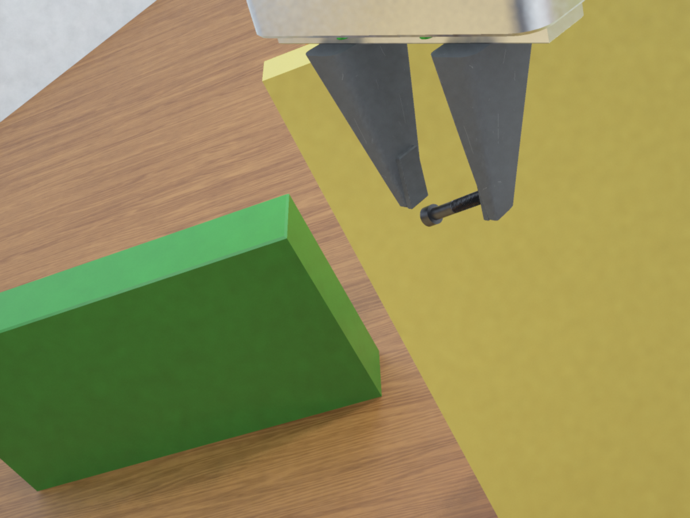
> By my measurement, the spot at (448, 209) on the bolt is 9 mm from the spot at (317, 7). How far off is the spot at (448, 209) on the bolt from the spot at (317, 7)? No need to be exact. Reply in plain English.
I think there's been a mix-up: it looks like 9 centimetres, not 9 mm.
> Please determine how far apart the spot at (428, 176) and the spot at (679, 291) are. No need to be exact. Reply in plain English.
I'd say 19 centimetres.
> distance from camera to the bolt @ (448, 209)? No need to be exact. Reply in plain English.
32 centimetres from the camera.
